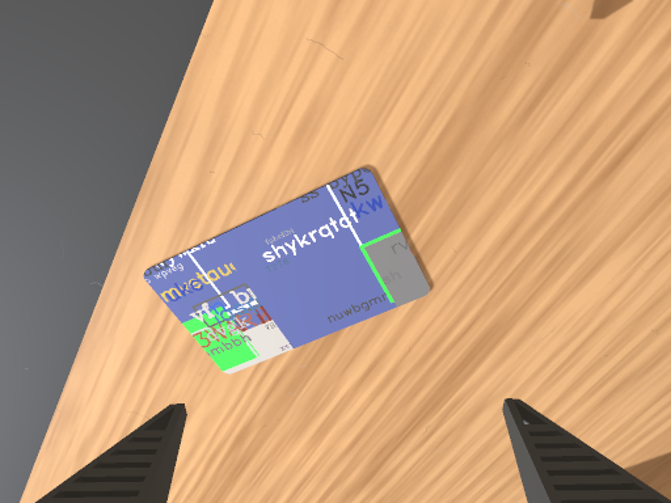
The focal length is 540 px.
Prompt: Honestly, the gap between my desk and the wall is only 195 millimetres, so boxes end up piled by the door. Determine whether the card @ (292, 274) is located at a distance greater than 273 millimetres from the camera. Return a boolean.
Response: false

